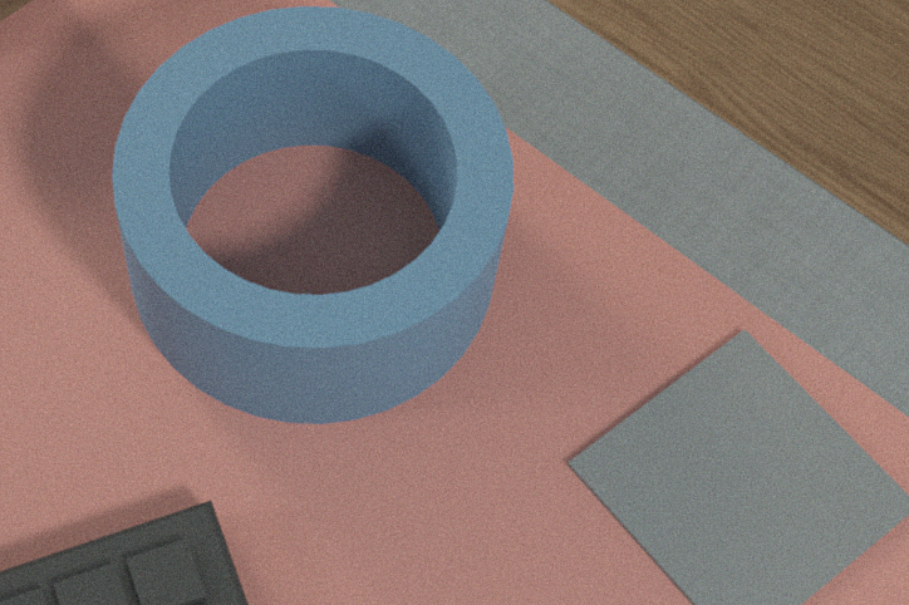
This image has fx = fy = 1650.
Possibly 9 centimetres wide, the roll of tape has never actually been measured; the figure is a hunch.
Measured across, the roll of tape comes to 10 centimetres.
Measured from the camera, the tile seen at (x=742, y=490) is 44 centimetres away.
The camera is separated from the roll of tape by 47 centimetres.
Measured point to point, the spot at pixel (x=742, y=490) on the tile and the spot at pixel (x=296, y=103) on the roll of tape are 16 centimetres apart.
